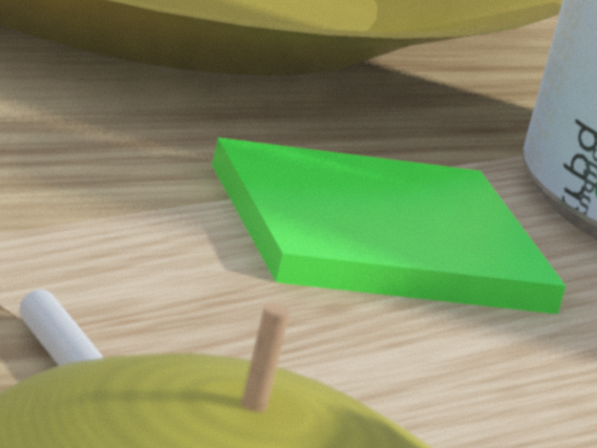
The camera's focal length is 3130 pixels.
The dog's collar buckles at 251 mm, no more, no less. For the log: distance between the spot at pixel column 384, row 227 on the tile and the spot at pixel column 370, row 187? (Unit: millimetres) 18 mm
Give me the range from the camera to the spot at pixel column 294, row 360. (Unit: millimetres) 480 mm
